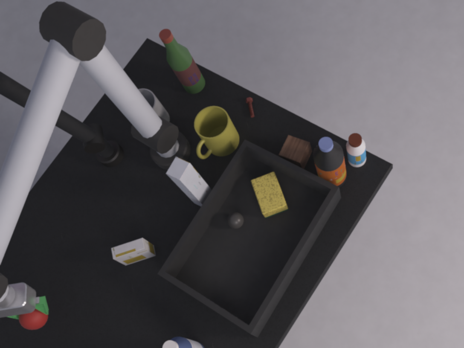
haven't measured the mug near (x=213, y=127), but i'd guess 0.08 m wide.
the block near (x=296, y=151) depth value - 1.36 m
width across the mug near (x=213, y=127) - 0.1 m
